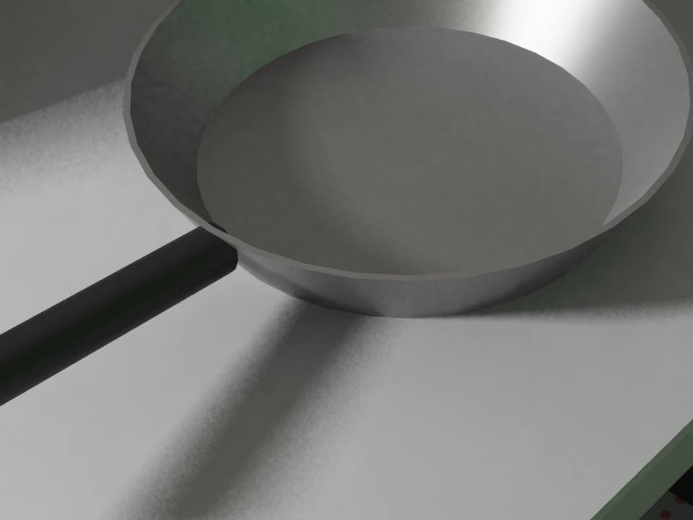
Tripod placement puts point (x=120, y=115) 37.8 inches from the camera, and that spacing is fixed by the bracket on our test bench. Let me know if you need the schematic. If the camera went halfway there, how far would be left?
18.9 inches
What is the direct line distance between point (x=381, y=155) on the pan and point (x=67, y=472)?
~10.3 inches
